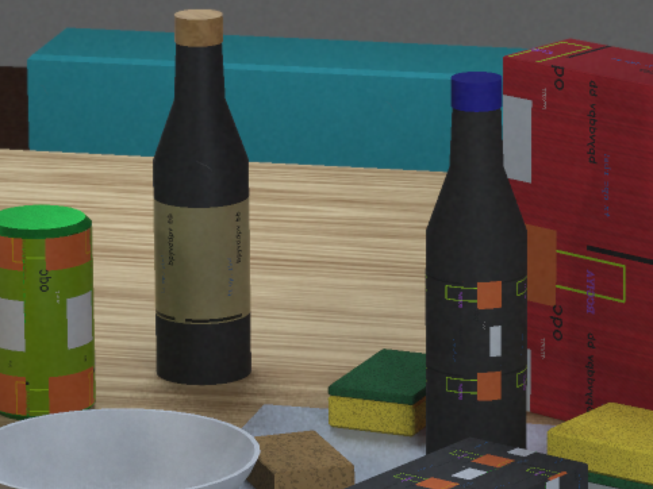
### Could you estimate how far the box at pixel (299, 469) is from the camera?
approx. 9.2 ft

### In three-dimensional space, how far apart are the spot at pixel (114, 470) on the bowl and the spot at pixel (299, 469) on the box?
approx. 0.4 ft

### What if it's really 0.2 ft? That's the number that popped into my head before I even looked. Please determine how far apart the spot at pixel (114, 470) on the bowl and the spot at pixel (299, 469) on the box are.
approx. 0.4 ft

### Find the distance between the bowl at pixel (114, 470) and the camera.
approx. 9.3 ft

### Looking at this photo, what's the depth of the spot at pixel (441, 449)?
approx. 9.2 ft

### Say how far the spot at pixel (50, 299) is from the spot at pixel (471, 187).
approx. 0.9 ft

